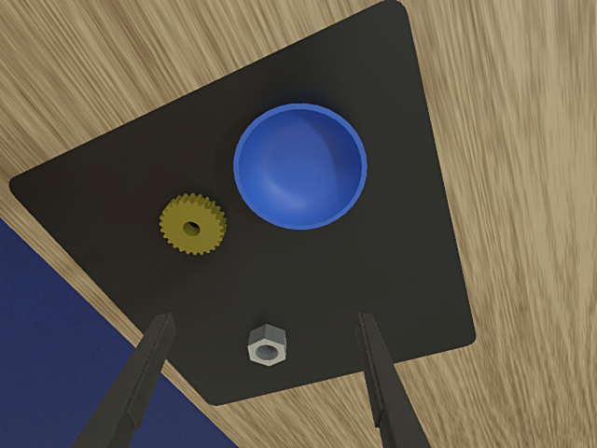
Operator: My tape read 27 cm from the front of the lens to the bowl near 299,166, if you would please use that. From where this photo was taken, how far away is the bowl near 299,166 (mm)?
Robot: 270 mm
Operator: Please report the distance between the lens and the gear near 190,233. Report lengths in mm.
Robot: 297 mm
